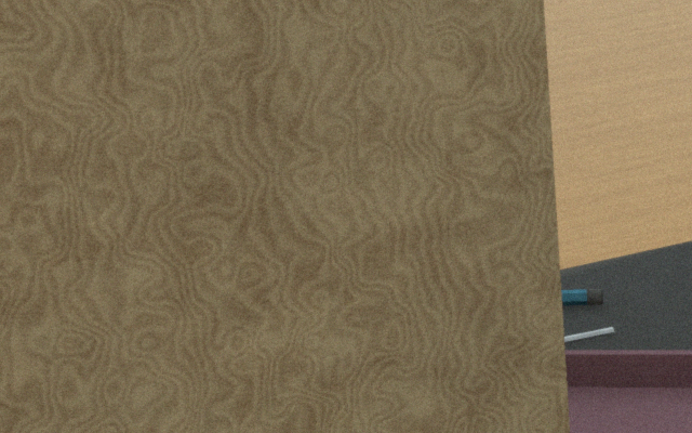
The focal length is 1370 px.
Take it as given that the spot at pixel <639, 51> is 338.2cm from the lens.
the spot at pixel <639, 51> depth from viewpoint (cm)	338.2
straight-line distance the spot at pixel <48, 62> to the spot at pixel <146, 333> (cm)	5.9
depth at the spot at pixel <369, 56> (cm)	27.5
